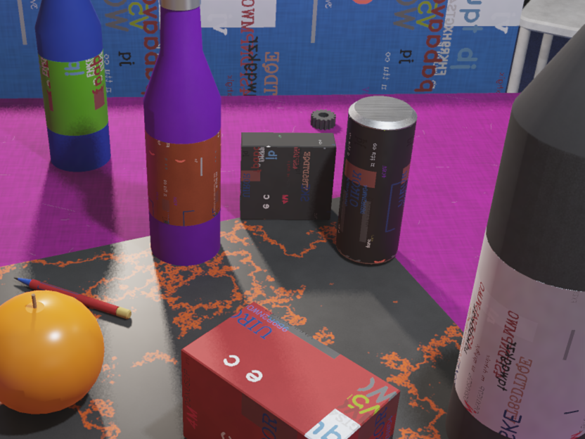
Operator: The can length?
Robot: Roughly 5.5 inches
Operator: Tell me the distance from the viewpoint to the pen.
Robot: Roughly 26.3 inches
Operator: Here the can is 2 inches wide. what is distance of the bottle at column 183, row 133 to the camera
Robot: Roughly 25.1 inches
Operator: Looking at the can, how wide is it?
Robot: 2 inches
